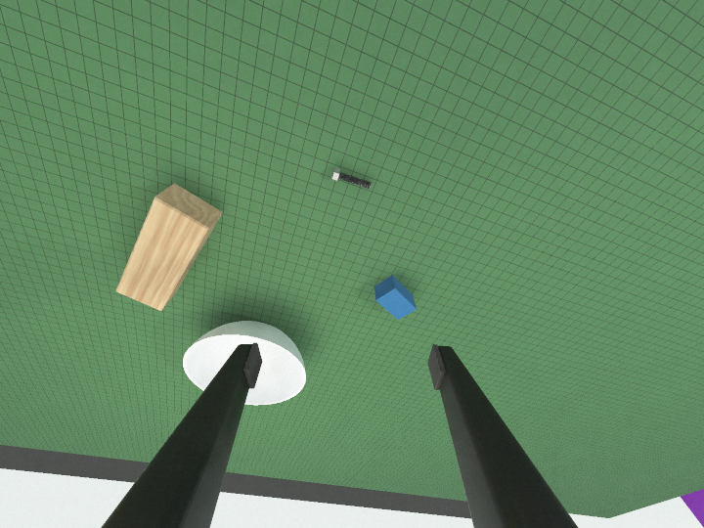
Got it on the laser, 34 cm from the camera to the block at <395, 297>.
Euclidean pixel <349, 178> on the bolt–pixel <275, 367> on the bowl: 32.1 cm.
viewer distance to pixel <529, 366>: 46.6 cm.
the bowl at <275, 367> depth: 44 cm.
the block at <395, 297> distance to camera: 34 cm.
